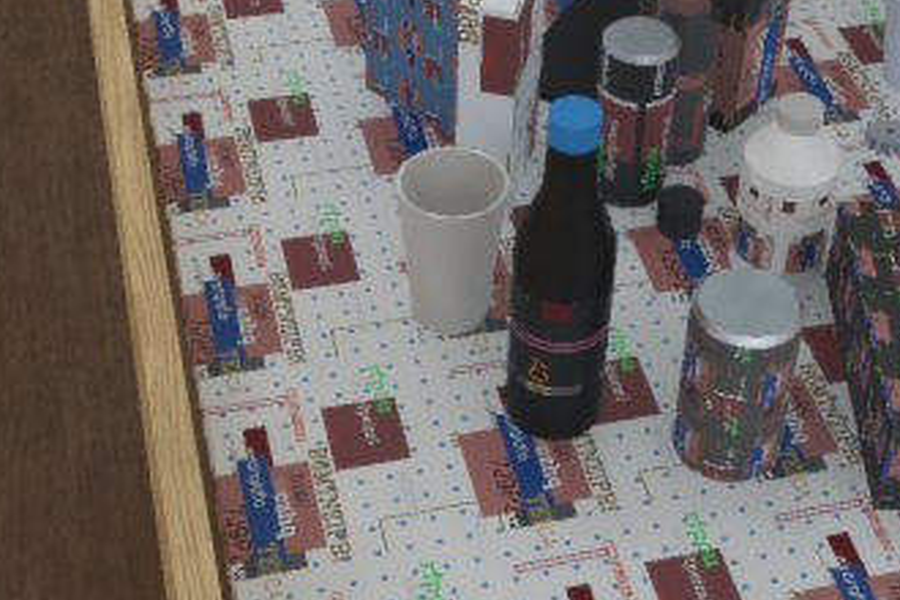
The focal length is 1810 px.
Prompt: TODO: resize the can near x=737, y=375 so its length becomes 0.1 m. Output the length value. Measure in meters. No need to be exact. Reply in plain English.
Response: The span of the can near x=737, y=375 along its longest direction is 0.13 m.

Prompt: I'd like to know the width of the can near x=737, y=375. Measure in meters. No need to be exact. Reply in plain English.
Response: The can near x=737, y=375 has a width of 0.06 m.

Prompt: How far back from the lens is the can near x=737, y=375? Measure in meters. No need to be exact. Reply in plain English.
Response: The z-distance from the camera to the can near x=737, y=375 is 1.03 m.

